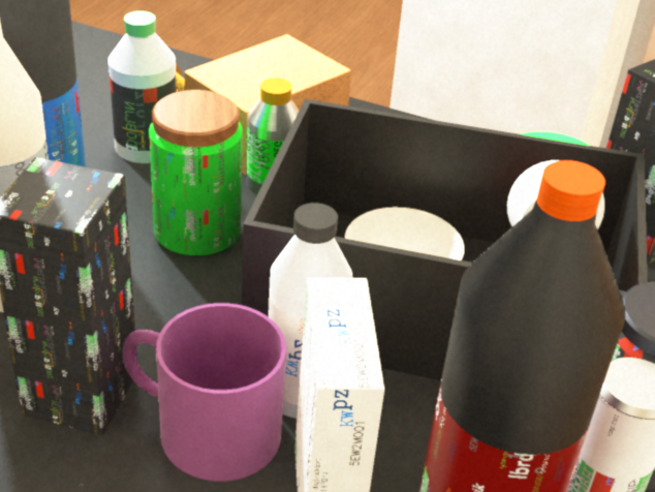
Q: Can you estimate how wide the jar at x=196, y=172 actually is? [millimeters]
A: 79
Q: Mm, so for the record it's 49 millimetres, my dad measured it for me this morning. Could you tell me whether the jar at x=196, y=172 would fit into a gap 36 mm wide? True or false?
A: false
